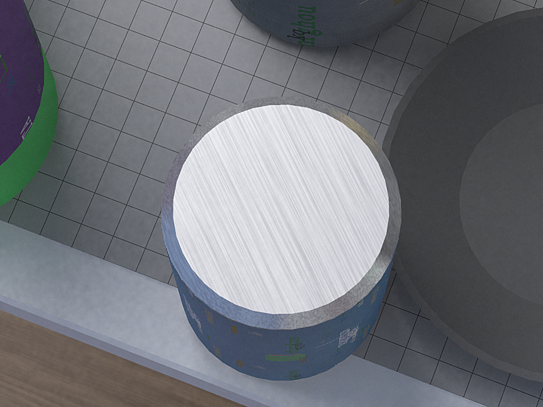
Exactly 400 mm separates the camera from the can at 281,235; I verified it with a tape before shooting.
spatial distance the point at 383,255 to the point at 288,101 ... 42 mm
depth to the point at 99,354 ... 1096 mm
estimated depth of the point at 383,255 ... 400 mm
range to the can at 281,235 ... 400 mm
